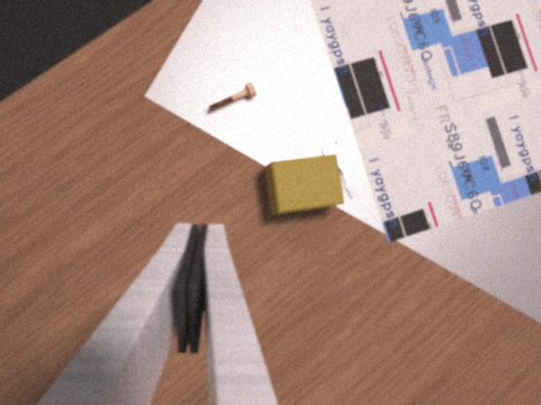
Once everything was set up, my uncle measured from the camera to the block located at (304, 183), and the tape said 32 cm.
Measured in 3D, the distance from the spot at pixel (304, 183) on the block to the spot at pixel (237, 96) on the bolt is 9.7 cm.
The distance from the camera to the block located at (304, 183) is 32 cm.
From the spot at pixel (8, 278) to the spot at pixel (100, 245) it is 7.7 cm.
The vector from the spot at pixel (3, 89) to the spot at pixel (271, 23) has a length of 117.7 cm.
